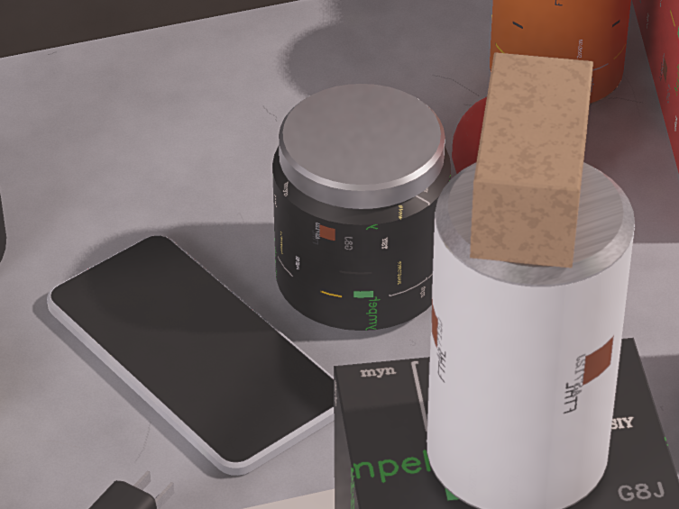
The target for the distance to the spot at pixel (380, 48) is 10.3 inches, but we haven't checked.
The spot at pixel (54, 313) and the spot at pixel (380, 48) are 10.7 inches apart.
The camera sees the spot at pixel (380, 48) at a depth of 49.7 inches.
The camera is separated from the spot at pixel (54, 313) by 43.4 inches.
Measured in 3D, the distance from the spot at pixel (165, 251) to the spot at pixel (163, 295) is 1.3 inches.
